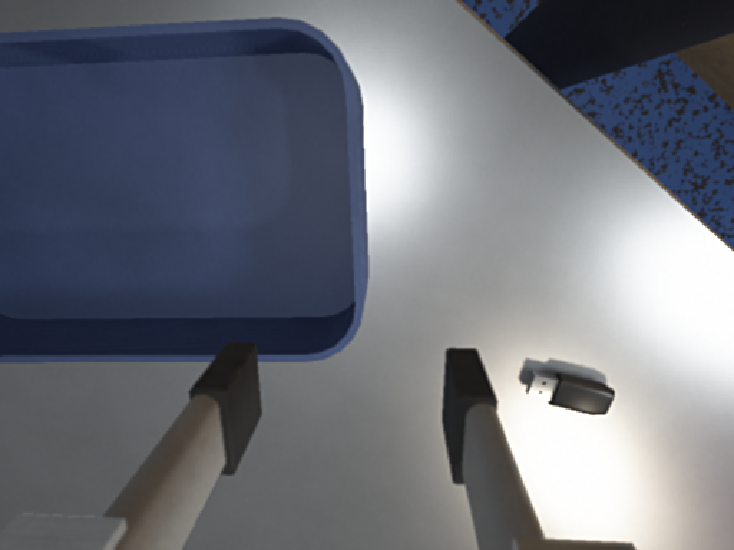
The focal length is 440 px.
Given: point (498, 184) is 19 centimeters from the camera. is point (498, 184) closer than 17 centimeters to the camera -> No.
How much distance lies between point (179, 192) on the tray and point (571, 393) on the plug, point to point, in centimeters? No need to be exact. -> 20
